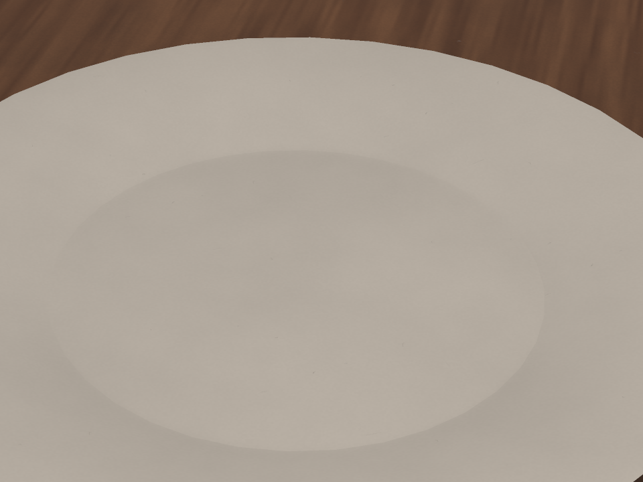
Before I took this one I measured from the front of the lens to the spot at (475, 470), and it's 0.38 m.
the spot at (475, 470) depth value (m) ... 0.38
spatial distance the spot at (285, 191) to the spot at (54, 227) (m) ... 0.072
